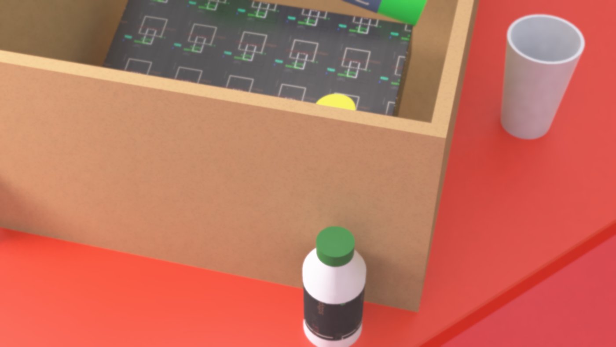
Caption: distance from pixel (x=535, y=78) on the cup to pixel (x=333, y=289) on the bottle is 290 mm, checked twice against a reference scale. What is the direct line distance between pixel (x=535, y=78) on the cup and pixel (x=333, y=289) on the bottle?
290 mm.
